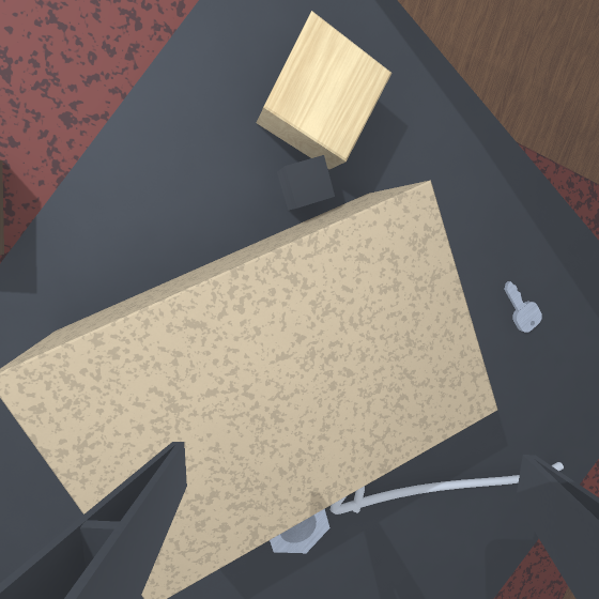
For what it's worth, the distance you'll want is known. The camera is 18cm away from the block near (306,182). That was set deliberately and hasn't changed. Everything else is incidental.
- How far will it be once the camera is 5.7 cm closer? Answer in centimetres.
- 12.3 cm.
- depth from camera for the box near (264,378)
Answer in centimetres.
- Approximately 14.8 cm.
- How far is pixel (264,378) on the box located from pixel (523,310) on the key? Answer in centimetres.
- Approximately 19 cm.
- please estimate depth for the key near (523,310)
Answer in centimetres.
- Approximately 24.6 cm.
